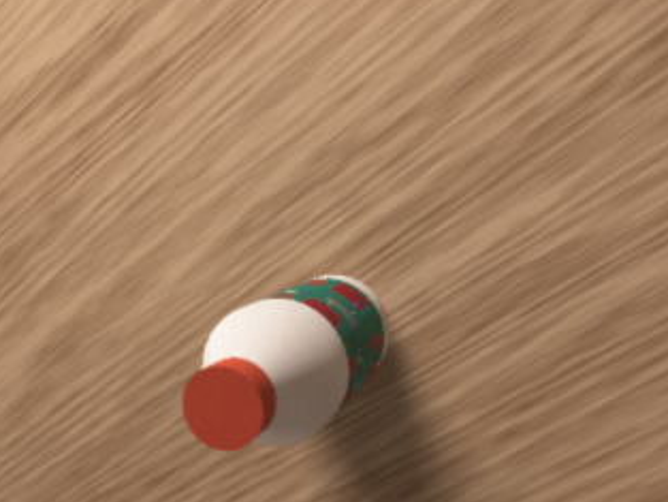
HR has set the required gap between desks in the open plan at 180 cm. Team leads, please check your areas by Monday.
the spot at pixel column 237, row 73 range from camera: 37 cm
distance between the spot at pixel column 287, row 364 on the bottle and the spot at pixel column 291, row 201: 14 cm
